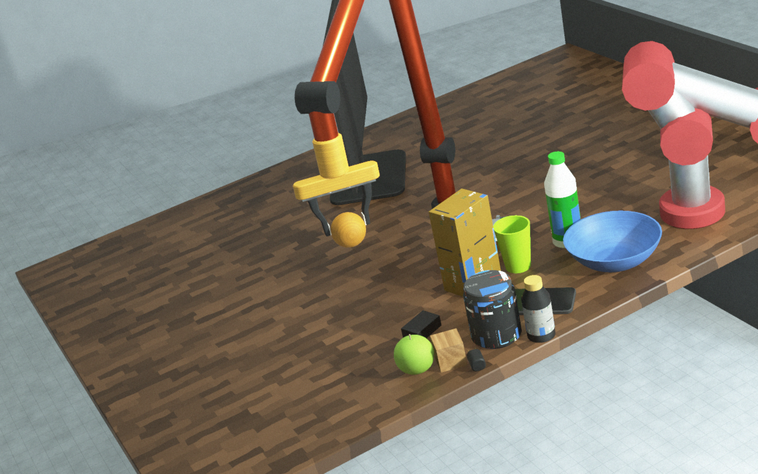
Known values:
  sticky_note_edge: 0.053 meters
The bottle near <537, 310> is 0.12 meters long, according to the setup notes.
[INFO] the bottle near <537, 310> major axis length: 0.12 meters.
